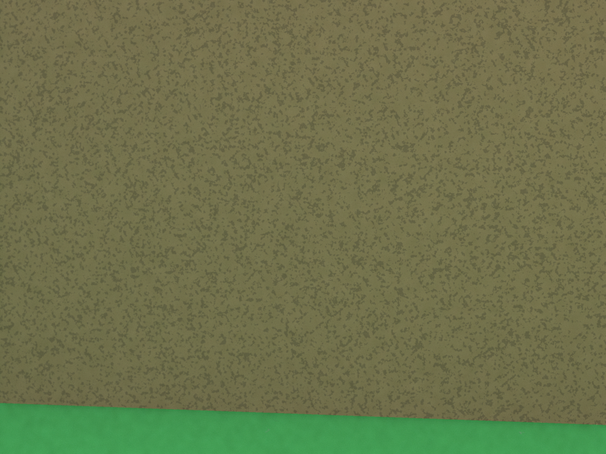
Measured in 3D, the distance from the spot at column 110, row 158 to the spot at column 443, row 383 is 10.2 cm.
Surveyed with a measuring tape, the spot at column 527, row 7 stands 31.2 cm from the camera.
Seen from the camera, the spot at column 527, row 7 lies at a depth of 31.2 cm.
